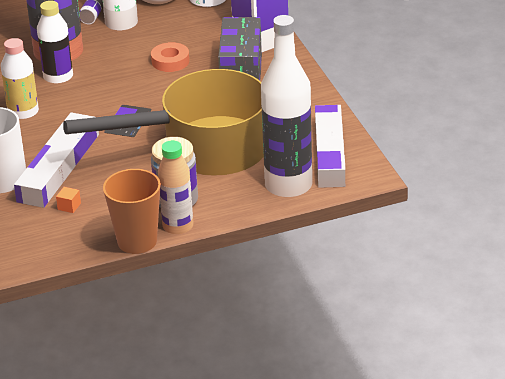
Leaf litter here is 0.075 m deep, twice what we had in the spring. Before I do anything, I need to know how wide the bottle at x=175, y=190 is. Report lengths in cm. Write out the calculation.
Distance from the camera ≈ 247.1 cm
Opposite edges: (160, 188), (190, 186)
Apparent size = √((190 − 160)² + (188 − 186)²) = 30 px
Focal length ≈ 1650 px
True size = distance from the camera × apparent size ÷ focal length = 247.1 × 30 ÷ 1650 = 4.5 cm
